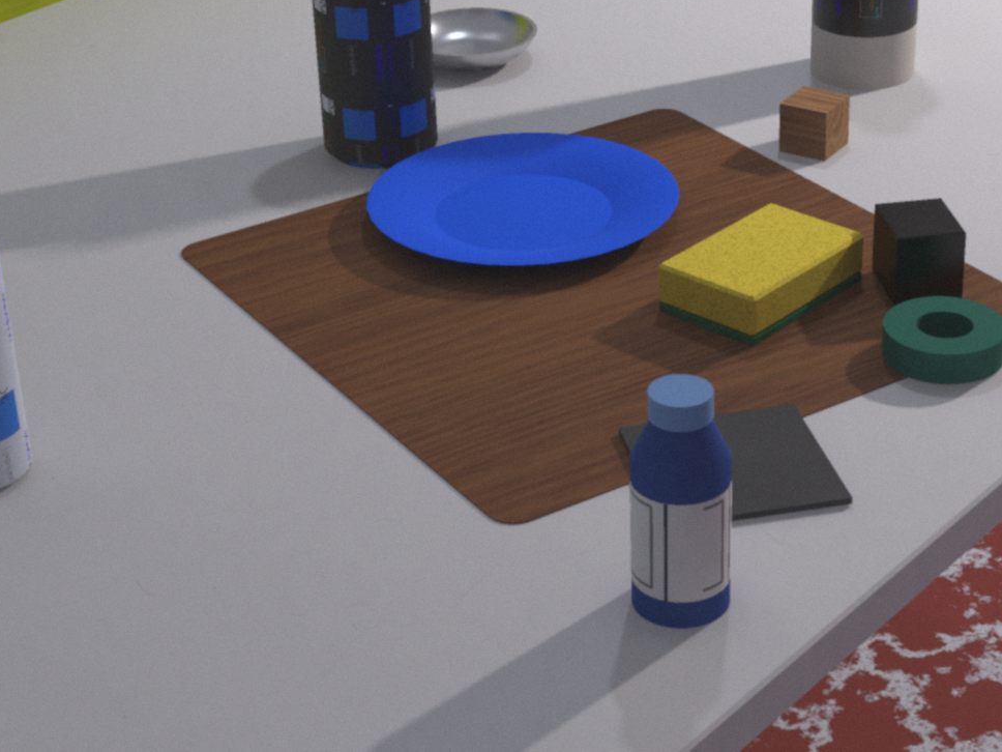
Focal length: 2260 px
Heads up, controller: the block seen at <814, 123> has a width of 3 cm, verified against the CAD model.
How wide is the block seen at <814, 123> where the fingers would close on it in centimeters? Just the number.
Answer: 3
